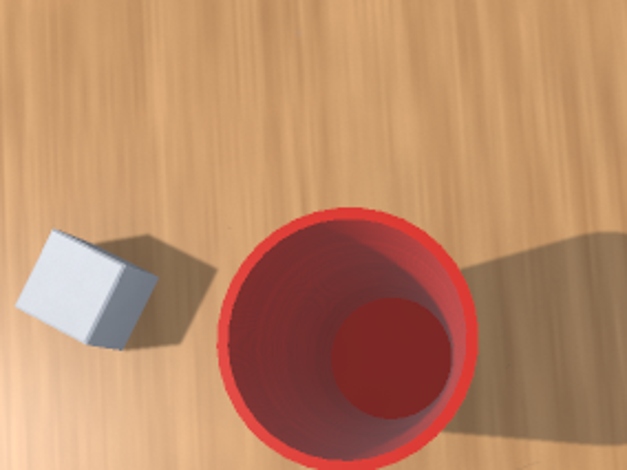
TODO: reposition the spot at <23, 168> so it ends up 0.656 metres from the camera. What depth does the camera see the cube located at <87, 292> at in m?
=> The cube located at <87, 292> sits about 0.313 metres away.
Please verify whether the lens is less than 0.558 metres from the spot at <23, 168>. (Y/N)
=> Y
